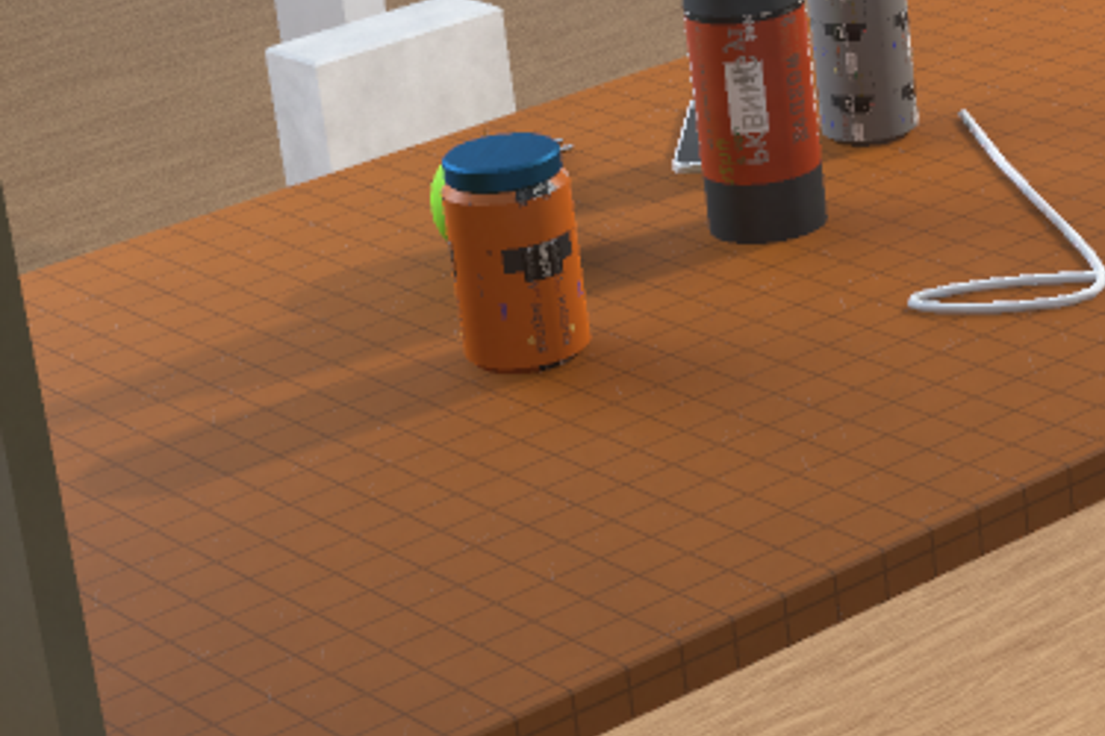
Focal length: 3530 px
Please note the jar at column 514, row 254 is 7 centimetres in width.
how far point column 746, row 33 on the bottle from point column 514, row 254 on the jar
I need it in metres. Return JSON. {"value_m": 0.24}
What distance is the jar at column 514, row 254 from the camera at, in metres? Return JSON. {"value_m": 2}
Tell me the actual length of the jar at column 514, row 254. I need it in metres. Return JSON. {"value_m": 0.13}
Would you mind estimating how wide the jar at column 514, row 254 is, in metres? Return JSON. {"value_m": 0.07}
